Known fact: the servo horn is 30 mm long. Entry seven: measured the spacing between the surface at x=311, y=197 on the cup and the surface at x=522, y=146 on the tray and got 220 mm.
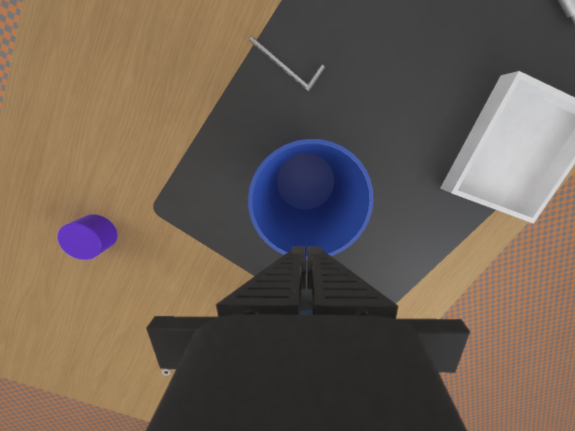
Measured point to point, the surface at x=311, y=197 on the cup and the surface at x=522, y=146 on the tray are 220 mm apart.
